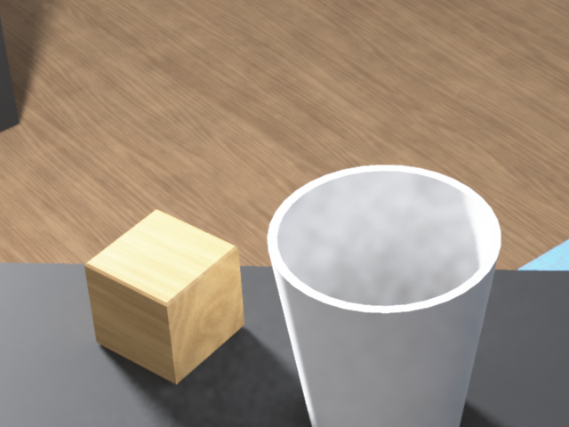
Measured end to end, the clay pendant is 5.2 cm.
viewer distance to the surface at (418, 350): 54 cm
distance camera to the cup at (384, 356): 54 cm
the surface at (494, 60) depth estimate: 290 cm
